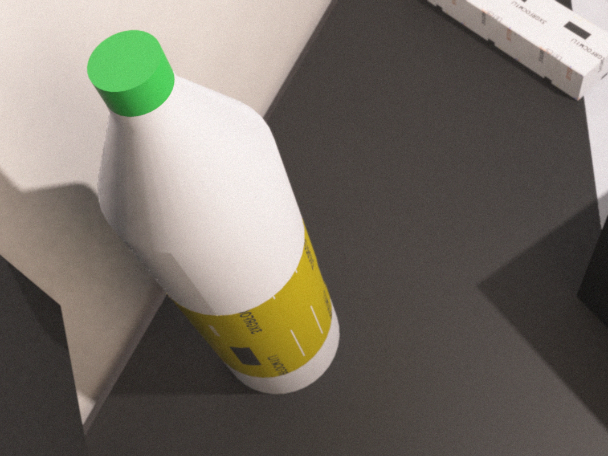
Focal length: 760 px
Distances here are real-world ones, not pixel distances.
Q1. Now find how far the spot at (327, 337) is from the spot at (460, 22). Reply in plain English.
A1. The spot at (460, 22) and the spot at (327, 337) are 319 mm apart.

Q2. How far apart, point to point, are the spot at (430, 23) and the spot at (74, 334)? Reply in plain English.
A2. A string stretched from the spot at (430, 23) to the spot at (74, 334) would measure 401 mm.

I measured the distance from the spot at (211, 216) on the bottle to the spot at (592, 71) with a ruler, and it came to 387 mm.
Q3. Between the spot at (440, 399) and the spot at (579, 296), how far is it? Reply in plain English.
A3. In the real scene, the spot at (579, 296) and the spot at (440, 399) are separated by 121 mm, point to point.

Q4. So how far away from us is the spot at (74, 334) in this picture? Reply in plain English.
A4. The depth of the spot at (74, 334) is 528 mm.

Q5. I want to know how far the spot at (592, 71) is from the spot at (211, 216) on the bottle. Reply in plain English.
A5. Measured in 3D, the distance from the spot at (211, 216) on the bottle to the spot at (592, 71) is 387 mm.

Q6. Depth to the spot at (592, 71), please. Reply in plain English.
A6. The camera sees the spot at (592, 71) at a depth of 588 mm.

